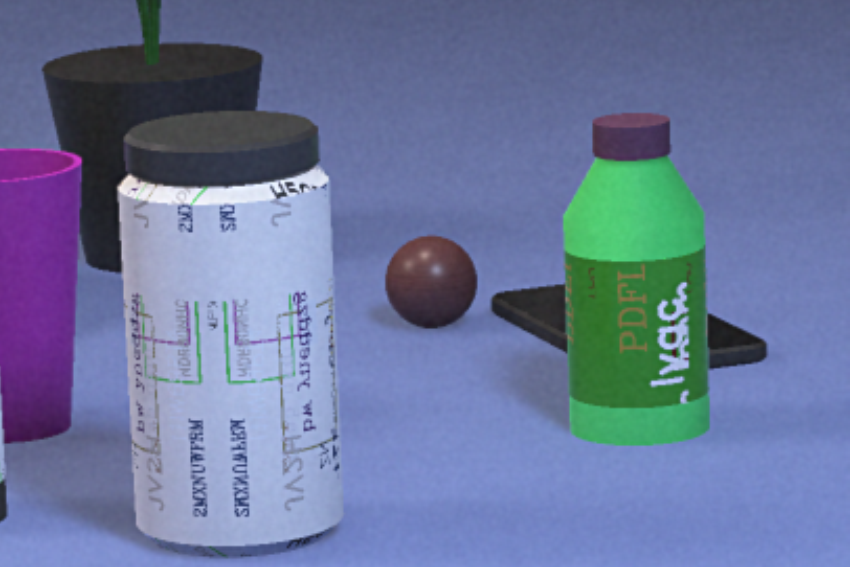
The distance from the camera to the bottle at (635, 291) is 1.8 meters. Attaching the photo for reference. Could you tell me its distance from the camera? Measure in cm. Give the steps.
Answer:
Depth = 180.0 cm (your figure)
Answer: 180.0 cm
